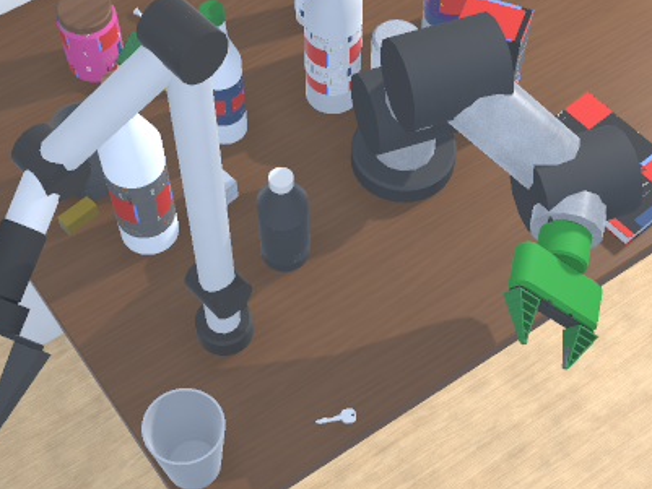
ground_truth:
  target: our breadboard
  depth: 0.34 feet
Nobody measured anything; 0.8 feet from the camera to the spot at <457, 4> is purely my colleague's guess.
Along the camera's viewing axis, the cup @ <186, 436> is 4.6 feet out.
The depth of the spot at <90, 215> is 5.1 feet.
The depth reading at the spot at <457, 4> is 5.4 feet.
